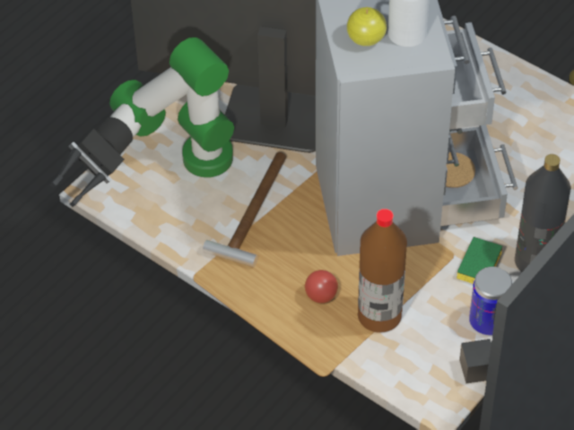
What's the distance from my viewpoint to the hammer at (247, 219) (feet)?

11.8

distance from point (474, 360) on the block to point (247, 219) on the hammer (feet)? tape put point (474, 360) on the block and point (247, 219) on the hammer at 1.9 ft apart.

1.9

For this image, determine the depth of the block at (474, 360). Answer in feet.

11.1

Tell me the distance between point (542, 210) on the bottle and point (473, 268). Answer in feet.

0.7

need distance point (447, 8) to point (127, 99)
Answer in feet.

5.9

